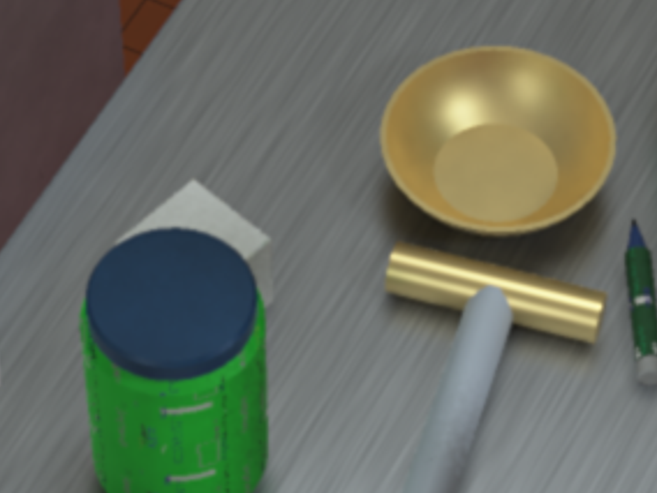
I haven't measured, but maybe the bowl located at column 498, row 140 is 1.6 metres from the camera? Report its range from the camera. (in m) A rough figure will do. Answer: 1.8 metres
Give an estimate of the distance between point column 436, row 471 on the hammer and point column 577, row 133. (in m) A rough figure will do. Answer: 0.2 metres
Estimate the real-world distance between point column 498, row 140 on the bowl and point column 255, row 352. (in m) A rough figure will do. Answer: 0.3 metres
